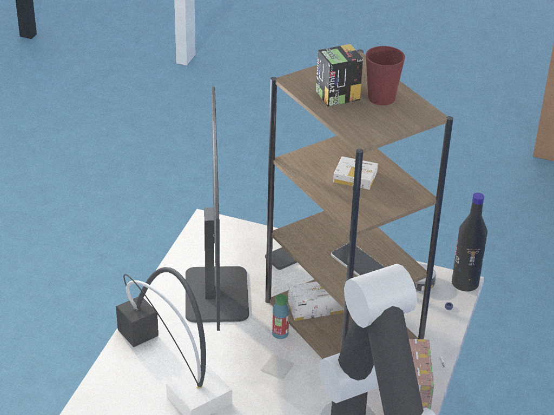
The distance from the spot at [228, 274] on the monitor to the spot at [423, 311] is 1.9ft.
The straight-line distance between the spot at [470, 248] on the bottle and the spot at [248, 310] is 2ft.
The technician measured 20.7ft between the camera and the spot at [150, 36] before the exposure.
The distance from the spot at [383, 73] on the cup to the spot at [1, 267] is 8.3ft.
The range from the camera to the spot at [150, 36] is 20.7ft.
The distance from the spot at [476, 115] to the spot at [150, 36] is 5.6ft.
